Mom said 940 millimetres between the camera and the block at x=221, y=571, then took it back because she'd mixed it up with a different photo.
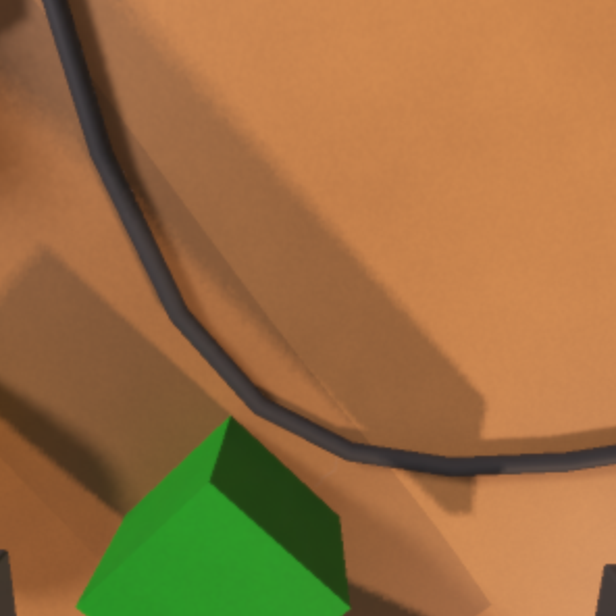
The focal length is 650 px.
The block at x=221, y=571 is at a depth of 87 millimetres.
